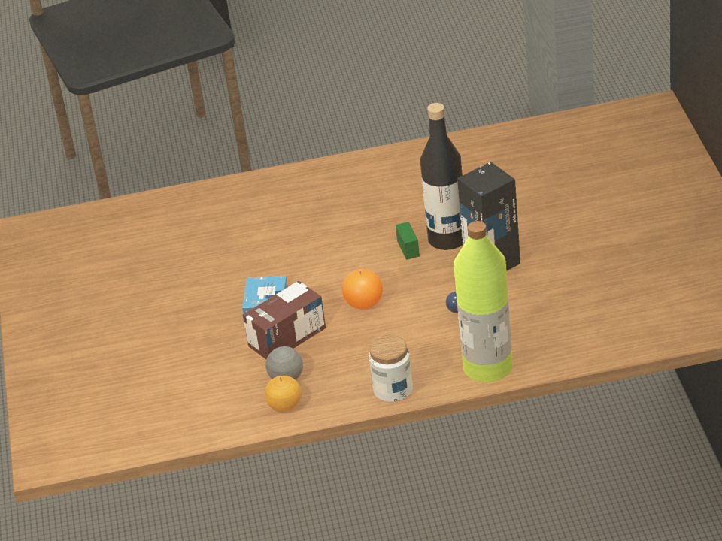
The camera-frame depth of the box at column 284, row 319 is 362 cm.
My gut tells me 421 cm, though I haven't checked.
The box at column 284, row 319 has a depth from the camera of 362 cm.
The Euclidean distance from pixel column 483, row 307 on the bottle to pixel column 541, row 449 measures 112 cm.
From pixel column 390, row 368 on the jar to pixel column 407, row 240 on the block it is 41 cm.
